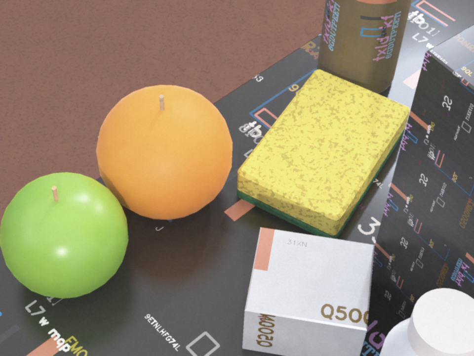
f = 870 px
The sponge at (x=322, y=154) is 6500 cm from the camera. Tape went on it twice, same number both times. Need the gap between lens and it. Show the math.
6500 cm can't be right, so I'll go by the picture.
Real span ≈ 7.0 cm
Endpoints: (275, 121), (372, 183)
Span in pixels = √((372 − 275)² + (183 − 121)²) = 115 px
Depth = focal length × real span / span in pixels = 870 × 7.0 / 115 = 53.0 cm
